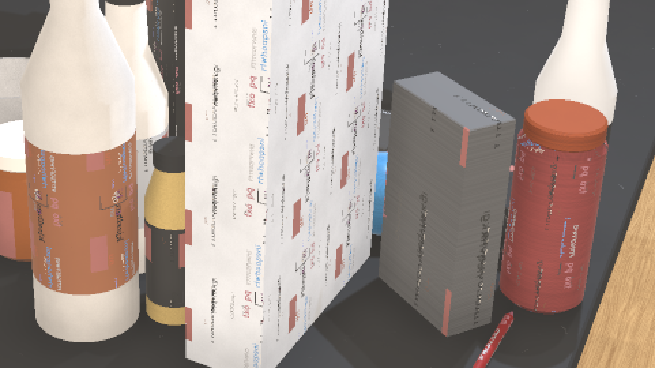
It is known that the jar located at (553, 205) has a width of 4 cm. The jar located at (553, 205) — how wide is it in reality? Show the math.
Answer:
True span = 4.0 cm (as stated)
Answer: 4.0 cm
